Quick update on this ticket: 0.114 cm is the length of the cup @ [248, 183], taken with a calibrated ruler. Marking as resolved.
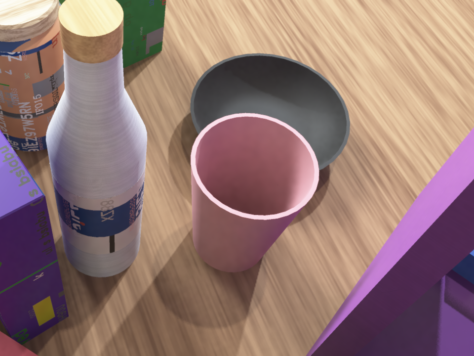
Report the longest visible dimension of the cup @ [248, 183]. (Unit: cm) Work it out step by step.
0.114 cm can't be right, so I'll go by the picture.
Depth ~ 42.6 cm
Opposite edges: (193, 240), (288, 125)
Size in pixels = sqrt((288 - 193)**2 + (240 - 125)**2) = 149 px
Focal length ~ 590 px
Physical size = depth * size in pixels / focal length = 42.6 * 149 / 590 = 10.8 cm
